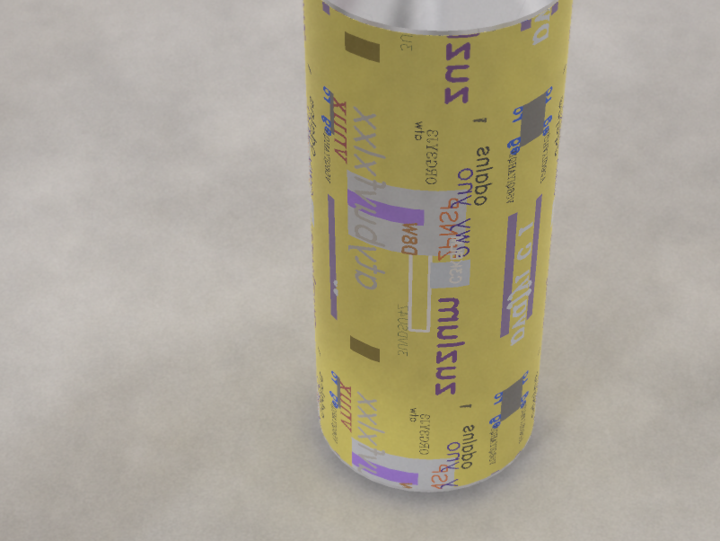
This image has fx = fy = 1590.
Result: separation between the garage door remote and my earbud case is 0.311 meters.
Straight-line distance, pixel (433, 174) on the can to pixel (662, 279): 0.142 meters.
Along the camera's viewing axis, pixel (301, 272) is 0.435 meters out.
